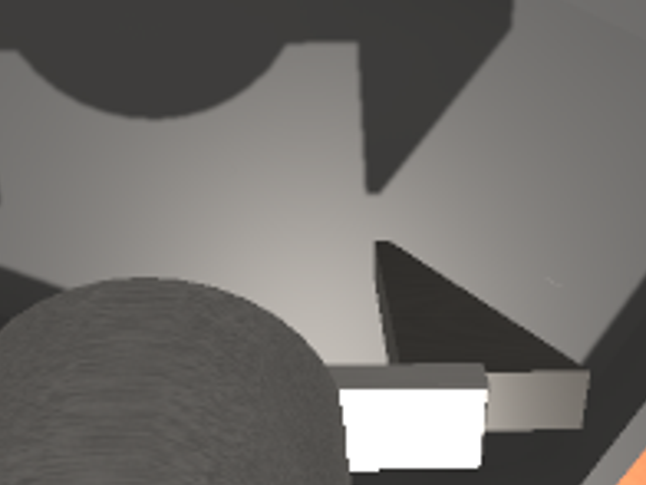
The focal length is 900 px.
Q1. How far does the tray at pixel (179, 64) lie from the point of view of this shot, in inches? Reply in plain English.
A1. Roughly 6.9 inches.

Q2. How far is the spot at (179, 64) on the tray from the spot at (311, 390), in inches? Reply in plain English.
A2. It comes to 3.1 inches.

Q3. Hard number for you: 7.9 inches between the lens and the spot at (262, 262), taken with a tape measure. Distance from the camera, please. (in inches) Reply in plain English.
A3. Depth: 7.9 inches.

